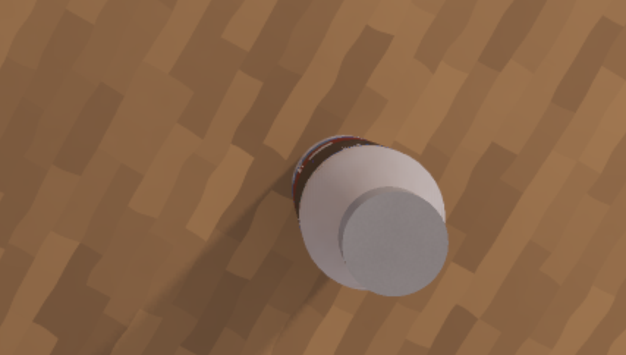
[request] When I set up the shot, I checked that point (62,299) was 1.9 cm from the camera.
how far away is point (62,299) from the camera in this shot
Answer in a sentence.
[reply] It looks closer to 35.6 cm, so I'd double-check that 1.9 cm.
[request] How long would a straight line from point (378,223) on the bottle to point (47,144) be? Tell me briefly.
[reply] 20 cm
